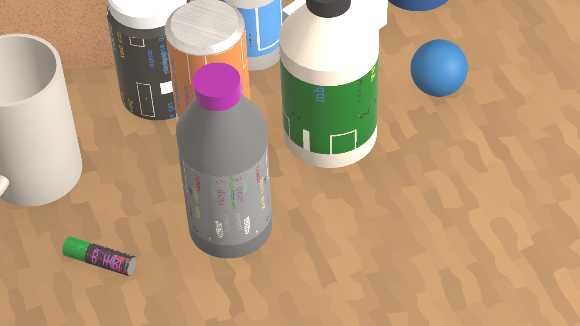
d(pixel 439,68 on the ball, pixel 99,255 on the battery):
11.1 inches
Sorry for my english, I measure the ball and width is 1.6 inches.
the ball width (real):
1.6 inches
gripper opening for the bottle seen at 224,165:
2.2 inches
